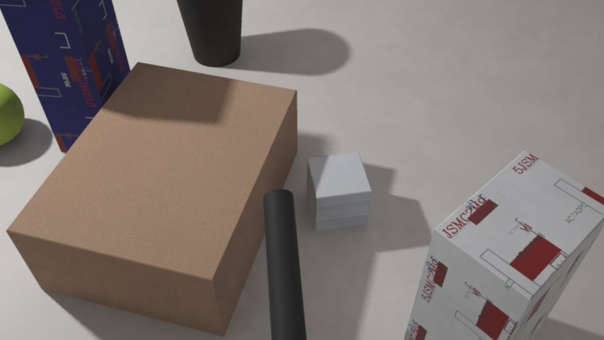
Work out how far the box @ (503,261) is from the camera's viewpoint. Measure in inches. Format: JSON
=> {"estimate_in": 12.3}
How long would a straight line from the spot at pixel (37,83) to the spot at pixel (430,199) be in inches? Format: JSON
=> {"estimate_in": 15.3}
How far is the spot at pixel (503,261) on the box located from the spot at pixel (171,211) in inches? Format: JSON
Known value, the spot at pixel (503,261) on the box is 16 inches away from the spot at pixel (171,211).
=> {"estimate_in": 16}
